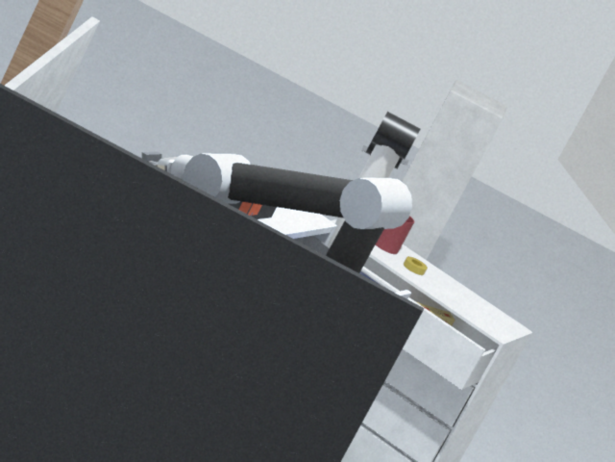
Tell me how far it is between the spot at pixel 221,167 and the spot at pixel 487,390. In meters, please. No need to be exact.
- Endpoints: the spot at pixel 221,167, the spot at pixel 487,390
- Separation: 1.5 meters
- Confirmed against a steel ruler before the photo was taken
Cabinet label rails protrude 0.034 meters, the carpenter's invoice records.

1.5 meters.

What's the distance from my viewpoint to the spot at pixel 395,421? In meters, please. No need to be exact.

About 5.3 meters.

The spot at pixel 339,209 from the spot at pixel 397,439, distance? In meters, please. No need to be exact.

About 1.5 meters.

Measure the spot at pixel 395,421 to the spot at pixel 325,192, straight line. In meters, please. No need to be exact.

About 1.5 meters.

